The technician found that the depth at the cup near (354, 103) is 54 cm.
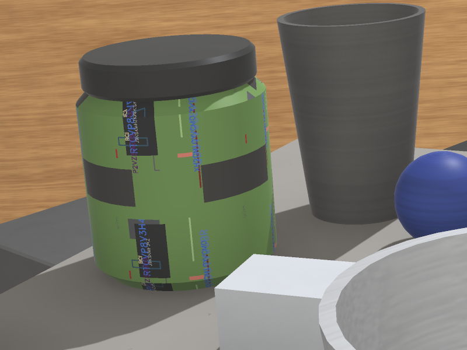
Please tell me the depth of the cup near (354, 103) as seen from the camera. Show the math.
Depth = 54.0 cm (your figure)
There's nothing to calculate: the depth is 54.0 cm.
